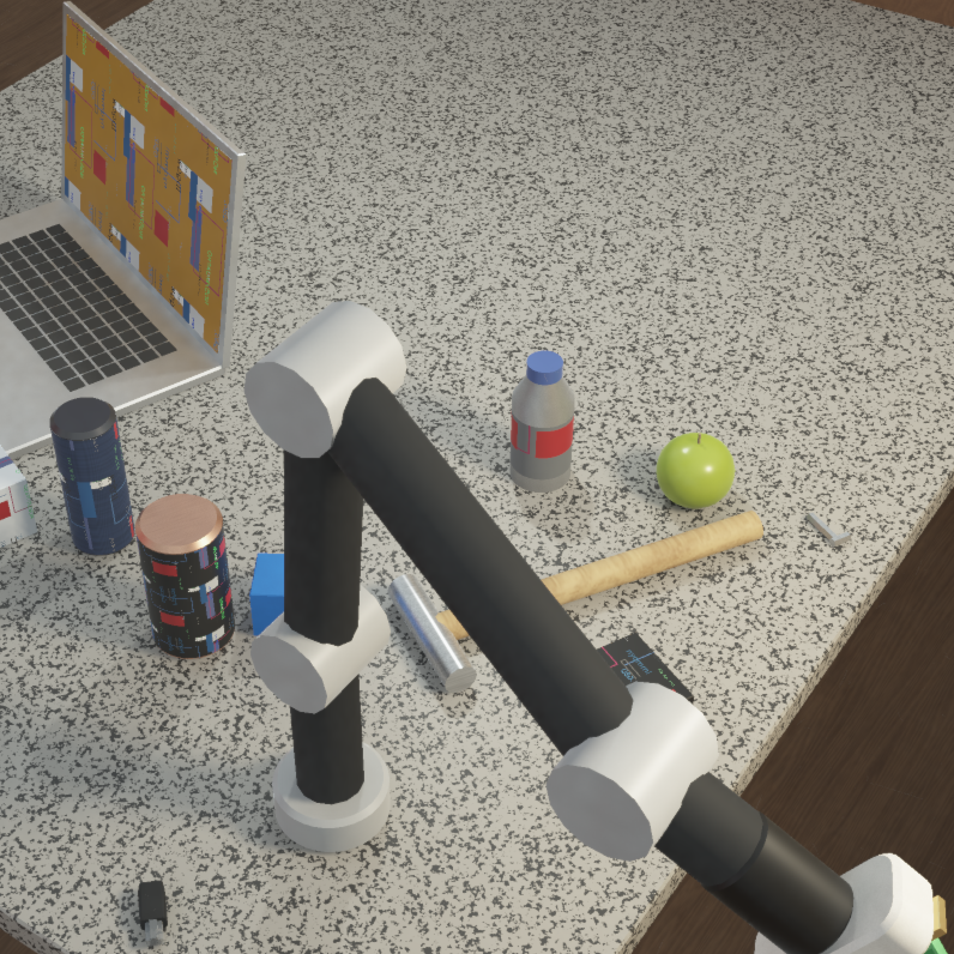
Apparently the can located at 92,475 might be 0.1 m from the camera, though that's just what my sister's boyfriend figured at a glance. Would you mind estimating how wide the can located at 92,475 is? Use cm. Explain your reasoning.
Distance from the camera ≈ 141.9 cm
Edge pixels: (62, 482), (125, 470)
Size in the image = √((125 − 62)² + (482 − 470)²) = 64 px
Focal length ≈ 1760 px
True size = distance from the camera × size in the image / focal length = 141.9 × 64 / 1760 = 5.2 cm
